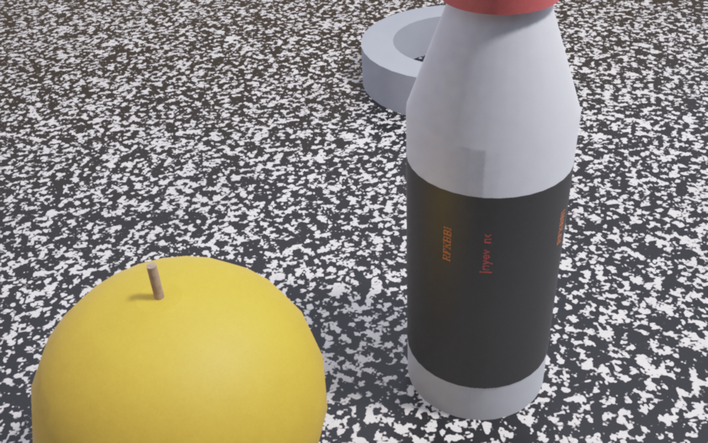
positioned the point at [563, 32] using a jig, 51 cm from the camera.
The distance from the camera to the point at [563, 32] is 51 cm.
